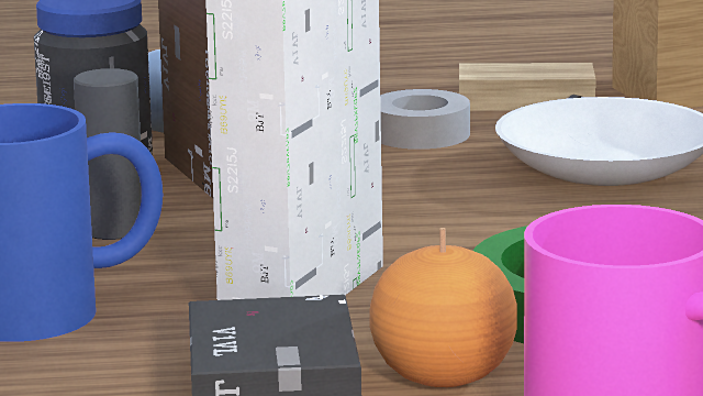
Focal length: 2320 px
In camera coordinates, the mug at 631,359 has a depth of 0.85 metres.
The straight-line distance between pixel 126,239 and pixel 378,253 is 0.12 metres.
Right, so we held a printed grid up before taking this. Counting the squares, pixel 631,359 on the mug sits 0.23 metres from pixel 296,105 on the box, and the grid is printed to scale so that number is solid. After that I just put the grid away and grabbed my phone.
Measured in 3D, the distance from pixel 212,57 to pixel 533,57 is 0.51 metres.
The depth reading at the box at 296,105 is 1.01 metres.
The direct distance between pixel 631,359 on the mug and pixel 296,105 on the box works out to 0.23 metres.
